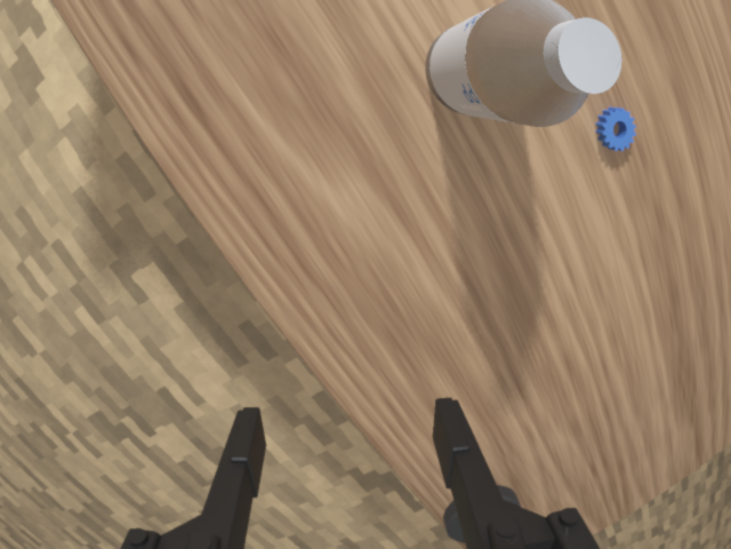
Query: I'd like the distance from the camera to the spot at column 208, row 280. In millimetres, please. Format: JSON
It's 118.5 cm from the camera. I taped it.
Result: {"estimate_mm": 1185}
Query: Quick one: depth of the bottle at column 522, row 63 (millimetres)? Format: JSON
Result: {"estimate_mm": 170}
